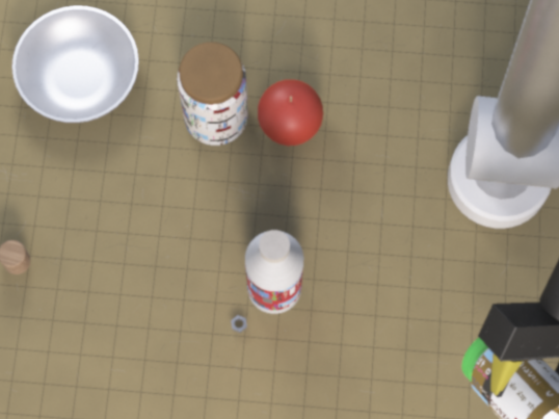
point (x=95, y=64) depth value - 150.3 cm
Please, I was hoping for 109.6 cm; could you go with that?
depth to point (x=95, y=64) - 150.3 cm
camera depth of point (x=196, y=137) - 146.8 cm
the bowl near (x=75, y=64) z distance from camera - 150.3 cm
